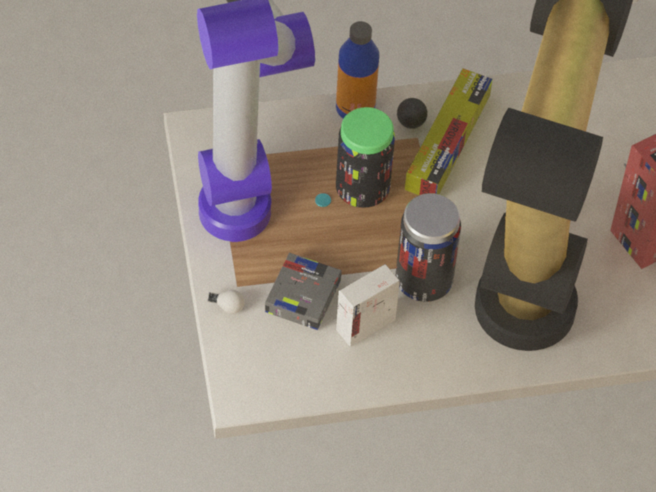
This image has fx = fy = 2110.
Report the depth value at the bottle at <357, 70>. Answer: 2.82 m
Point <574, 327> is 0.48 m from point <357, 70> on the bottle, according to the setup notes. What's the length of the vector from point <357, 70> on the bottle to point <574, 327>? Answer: 0.48 m
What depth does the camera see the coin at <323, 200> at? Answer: 3.03 m
